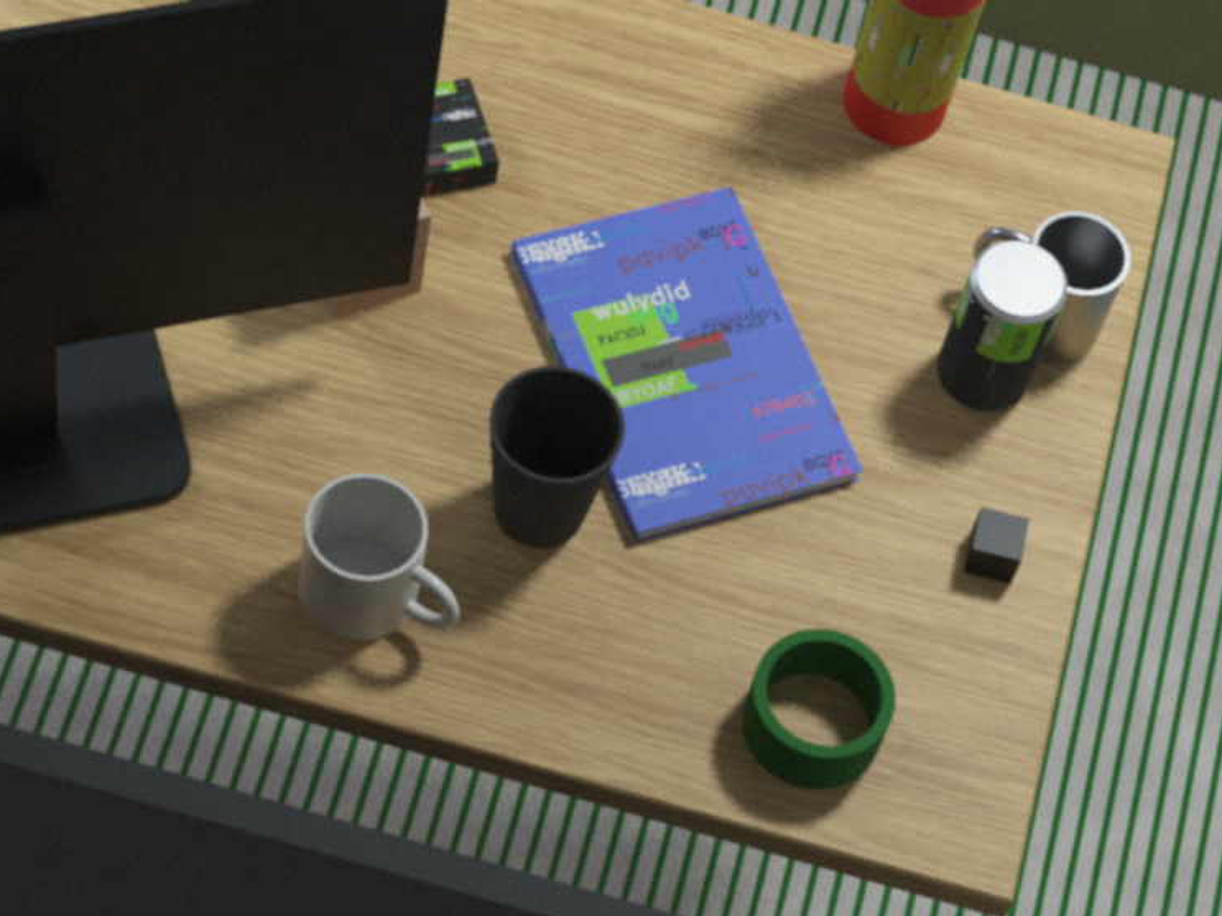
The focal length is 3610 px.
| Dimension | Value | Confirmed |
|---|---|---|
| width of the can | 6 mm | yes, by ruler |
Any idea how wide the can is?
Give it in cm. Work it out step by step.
6 mm can't be right, so I'll go by the picture.
Distance ≈ 241.9 cm
Endpoints: (956, 308), (1045, 344)
Size in pixels = √((1045 - 956)² + (344 - 308)²) = 96 px
Actual size = distance × size in pixels / focal length = 241.9 × 96 / 3610 = 6.4 cm
